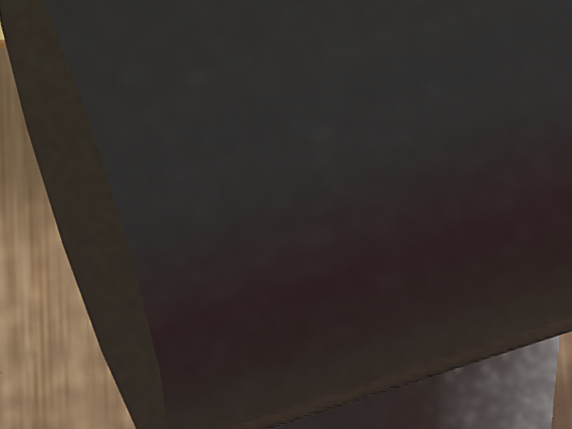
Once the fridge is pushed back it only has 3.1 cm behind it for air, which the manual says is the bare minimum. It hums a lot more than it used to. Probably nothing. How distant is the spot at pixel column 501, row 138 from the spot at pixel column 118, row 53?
Around 5.1 cm
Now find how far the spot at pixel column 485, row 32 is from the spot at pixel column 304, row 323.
Around 4.5 cm
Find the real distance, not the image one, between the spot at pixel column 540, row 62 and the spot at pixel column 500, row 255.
Around 2.7 cm
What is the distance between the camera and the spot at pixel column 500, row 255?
Around 63.4 cm
